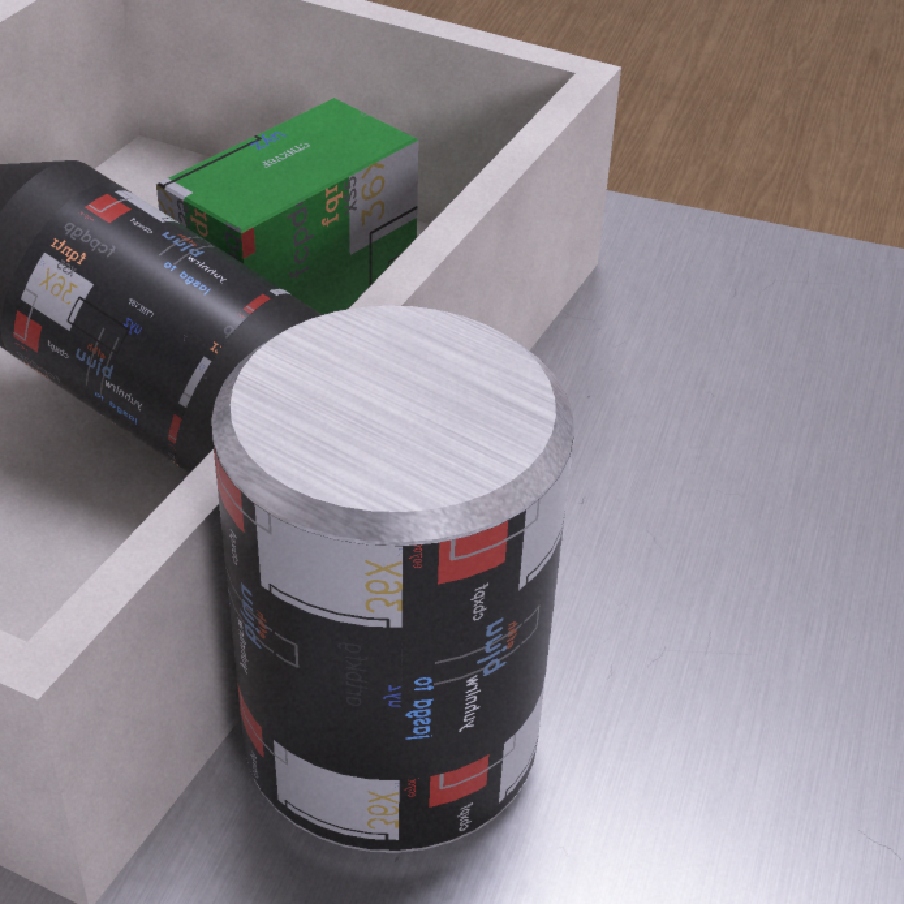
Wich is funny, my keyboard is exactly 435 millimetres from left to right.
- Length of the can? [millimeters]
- Roughly 125 millimetres.
